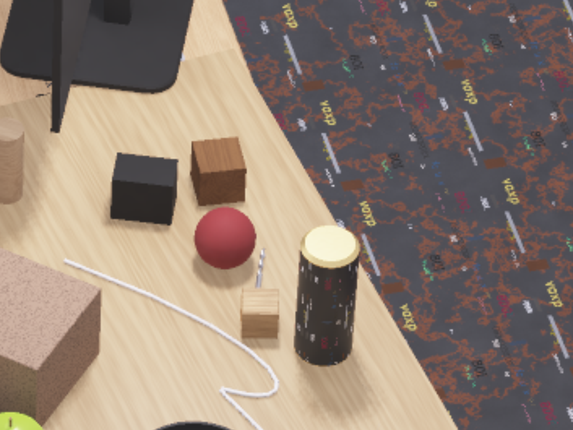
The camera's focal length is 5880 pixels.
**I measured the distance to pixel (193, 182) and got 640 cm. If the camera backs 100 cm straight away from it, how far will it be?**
740 cm

